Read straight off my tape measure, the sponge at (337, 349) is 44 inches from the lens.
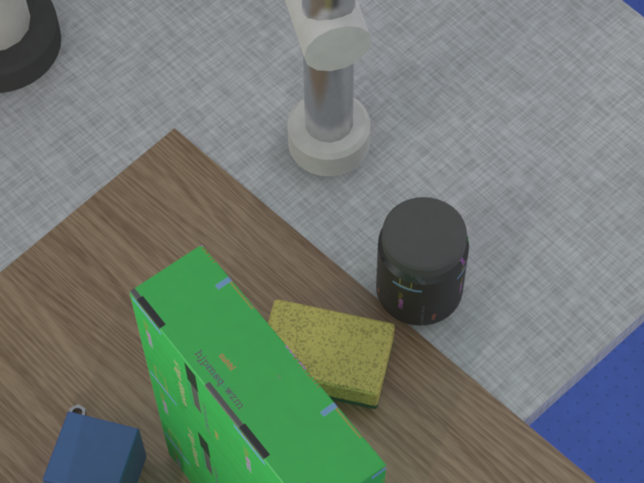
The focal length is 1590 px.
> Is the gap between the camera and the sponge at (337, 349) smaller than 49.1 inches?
Yes.
